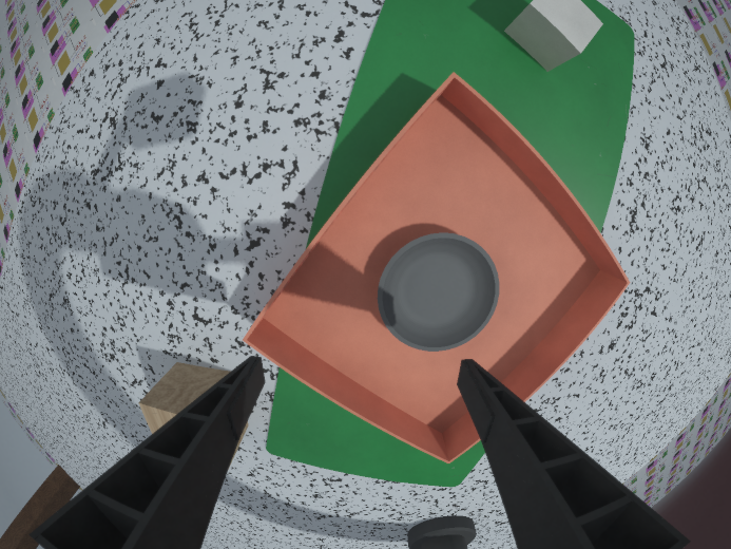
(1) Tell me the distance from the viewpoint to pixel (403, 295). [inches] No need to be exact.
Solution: about 8 inches
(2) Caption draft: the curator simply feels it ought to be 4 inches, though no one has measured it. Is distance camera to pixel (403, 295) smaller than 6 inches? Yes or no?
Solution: no
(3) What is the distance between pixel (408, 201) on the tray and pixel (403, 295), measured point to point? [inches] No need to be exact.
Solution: about 2 inches
